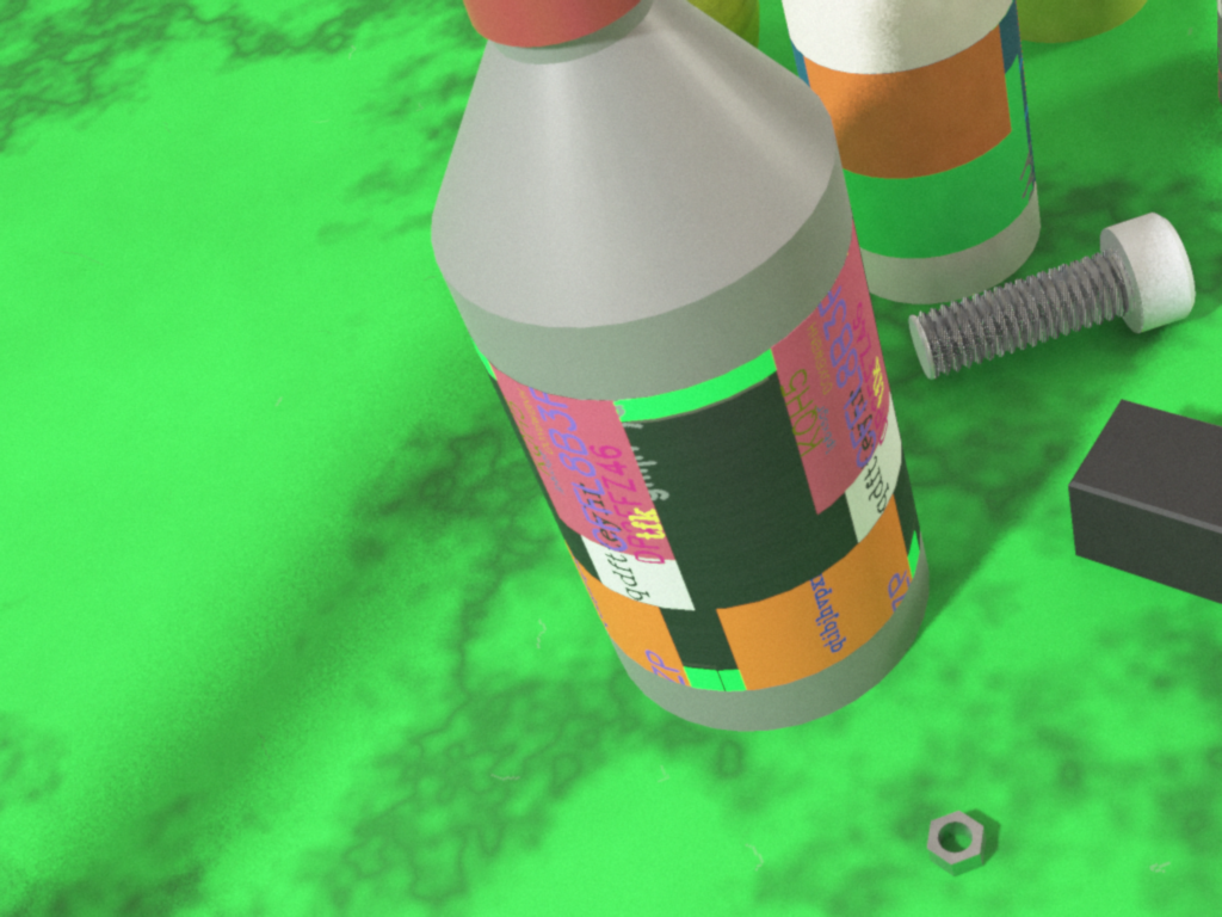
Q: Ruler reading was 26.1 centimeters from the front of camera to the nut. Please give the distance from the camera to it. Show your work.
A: Depth = 26.1 cm (your figure)
Answer: 26.1 cm
